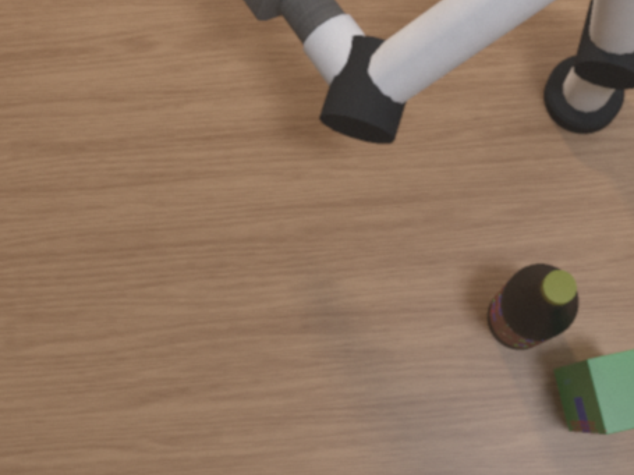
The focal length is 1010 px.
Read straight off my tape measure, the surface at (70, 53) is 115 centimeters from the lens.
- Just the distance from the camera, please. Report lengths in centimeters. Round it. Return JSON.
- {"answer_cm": 115}
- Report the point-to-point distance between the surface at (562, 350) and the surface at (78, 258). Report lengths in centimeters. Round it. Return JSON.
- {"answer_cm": 52}
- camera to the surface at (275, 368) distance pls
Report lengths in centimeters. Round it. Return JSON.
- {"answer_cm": 107}
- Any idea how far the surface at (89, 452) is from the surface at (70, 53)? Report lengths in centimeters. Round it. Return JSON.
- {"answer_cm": 43}
